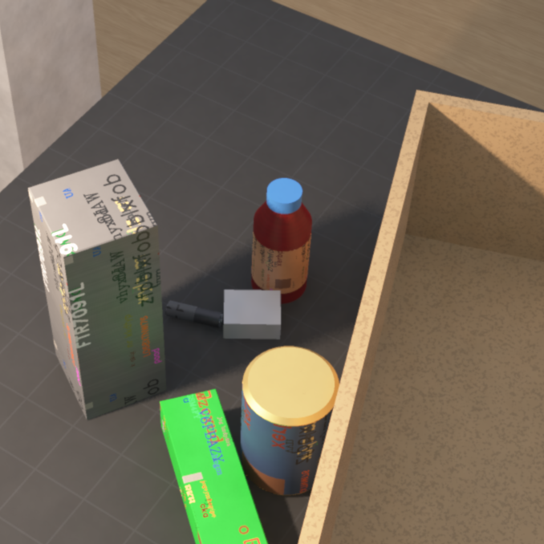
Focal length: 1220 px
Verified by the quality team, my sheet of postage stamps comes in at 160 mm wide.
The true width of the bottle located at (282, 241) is 50 mm.
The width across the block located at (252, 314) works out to 50 mm.
